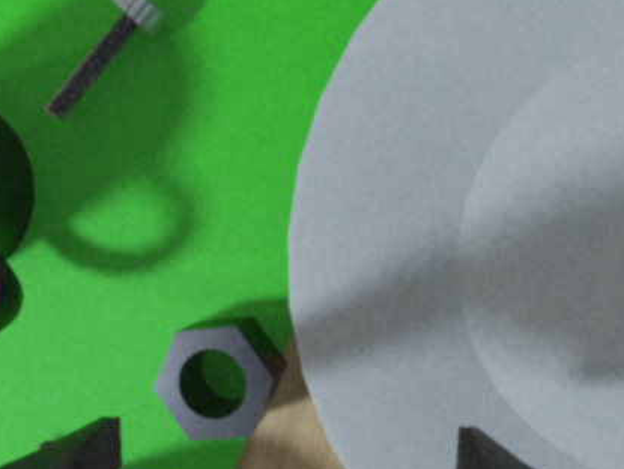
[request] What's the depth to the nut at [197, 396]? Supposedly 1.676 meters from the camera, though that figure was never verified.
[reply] 0.188 meters
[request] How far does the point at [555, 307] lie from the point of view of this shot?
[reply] 0.17 meters
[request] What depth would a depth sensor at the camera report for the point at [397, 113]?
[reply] 0.168 meters
